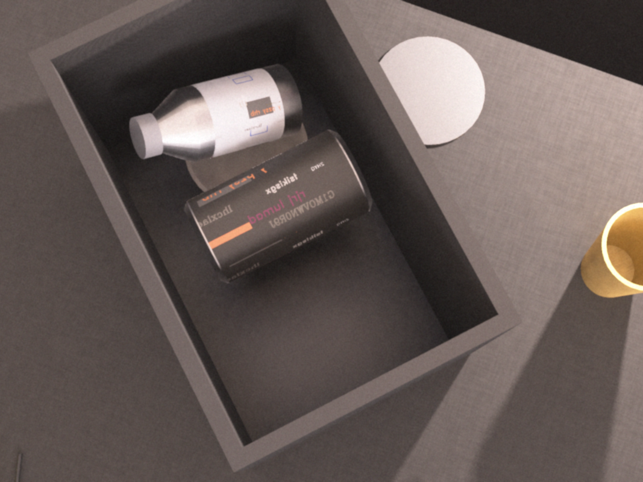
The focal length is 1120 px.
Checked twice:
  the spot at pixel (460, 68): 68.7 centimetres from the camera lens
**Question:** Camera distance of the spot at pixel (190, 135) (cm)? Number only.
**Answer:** 56.3

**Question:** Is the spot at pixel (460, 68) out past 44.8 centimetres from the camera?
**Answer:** Yep.

